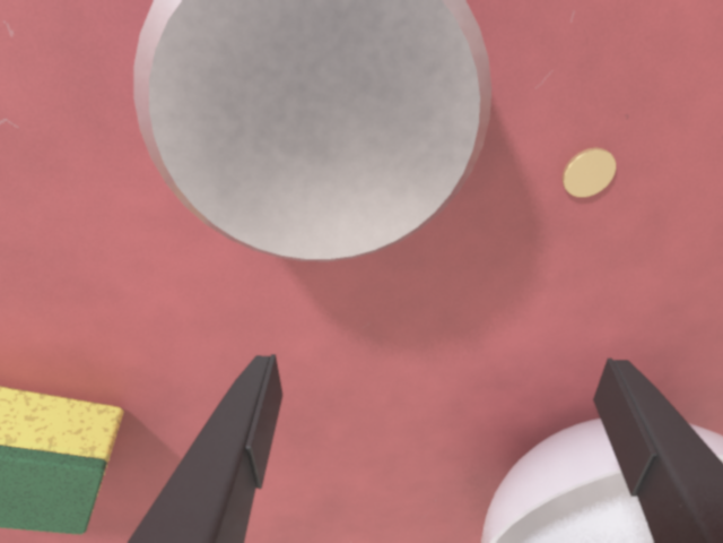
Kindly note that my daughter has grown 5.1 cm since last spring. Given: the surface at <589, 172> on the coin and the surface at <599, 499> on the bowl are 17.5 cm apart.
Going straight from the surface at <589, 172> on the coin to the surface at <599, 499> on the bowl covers 17.5 cm.
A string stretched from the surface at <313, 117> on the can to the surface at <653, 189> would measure 9.8 cm.
